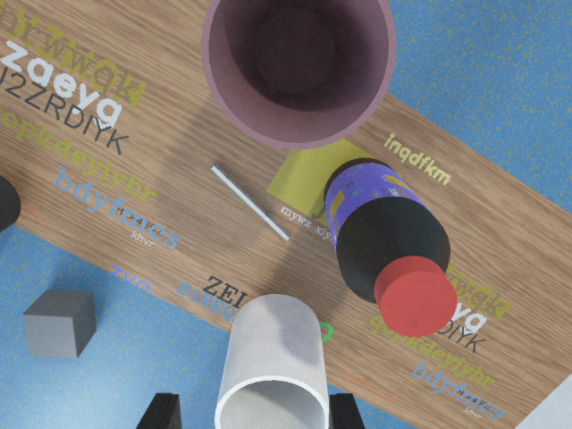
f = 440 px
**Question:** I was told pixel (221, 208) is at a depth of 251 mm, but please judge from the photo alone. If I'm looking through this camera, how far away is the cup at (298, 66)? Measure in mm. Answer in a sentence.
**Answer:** The z-distance from the camera to the cup at (298, 66) is 268 mm.

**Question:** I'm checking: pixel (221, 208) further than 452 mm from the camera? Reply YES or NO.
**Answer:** NO

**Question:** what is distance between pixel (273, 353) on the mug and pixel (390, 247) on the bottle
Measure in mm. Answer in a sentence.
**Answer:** In the real scene, pixel (273, 353) on the mug and pixel (390, 247) on the bottle are separated by 114 mm, point to point.

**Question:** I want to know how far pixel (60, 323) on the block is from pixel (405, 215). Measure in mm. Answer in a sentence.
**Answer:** As the crow flies, pixel (60, 323) on the block to pixel (405, 215) is 240 mm.

